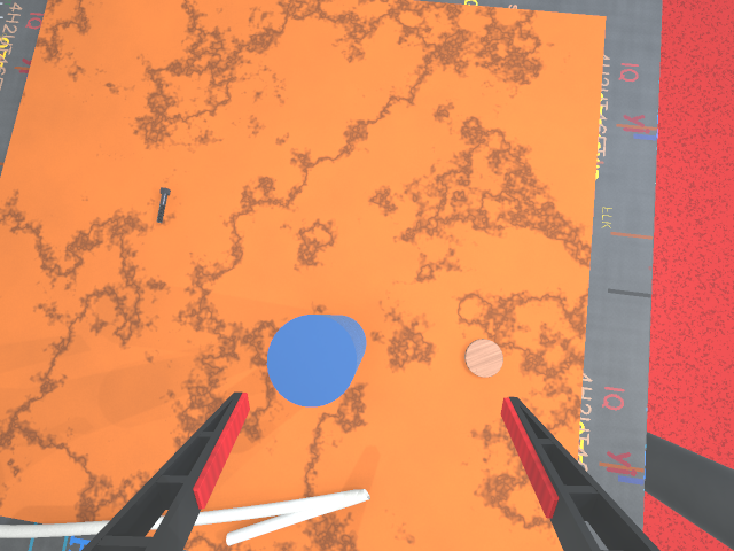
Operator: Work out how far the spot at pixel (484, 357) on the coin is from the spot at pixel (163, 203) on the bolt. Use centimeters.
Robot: Roughly 18.8 cm
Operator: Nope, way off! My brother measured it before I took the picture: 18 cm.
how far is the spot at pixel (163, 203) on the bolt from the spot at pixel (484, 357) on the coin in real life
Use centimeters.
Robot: 18 cm
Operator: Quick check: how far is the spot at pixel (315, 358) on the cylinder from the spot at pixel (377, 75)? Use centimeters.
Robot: Roughly 15.7 cm
